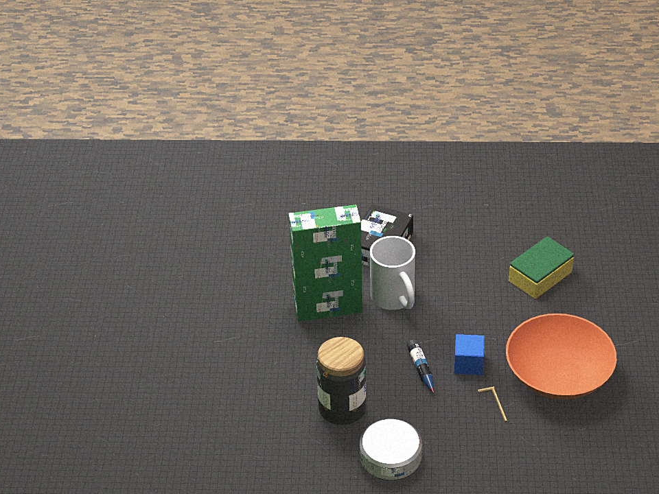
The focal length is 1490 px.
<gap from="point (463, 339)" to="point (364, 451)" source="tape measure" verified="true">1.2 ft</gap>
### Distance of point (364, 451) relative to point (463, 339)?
1.2 ft

